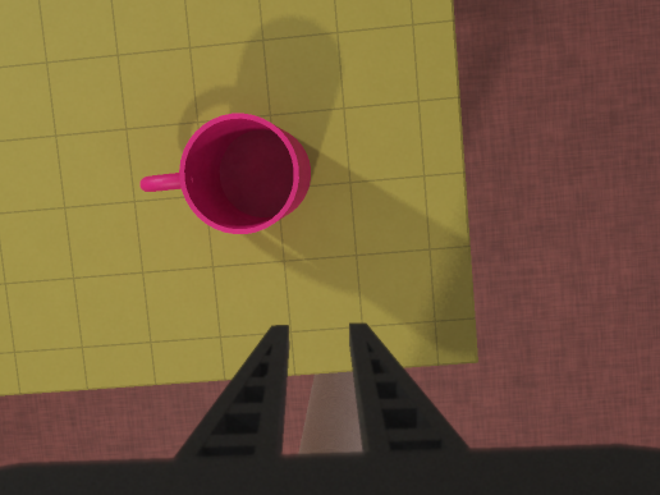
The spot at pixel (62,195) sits 0.445 meters from the camera.
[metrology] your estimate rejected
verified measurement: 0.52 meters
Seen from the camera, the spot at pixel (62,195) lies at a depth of 0.52 meters.
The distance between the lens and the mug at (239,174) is 0.507 meters.
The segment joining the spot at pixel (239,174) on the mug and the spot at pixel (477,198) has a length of 0.884 meters.
